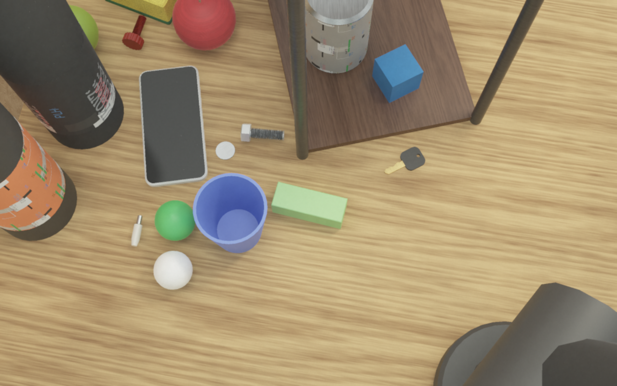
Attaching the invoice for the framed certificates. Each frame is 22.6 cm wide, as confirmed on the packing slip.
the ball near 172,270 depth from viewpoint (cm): 72.9
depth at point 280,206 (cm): 76.3
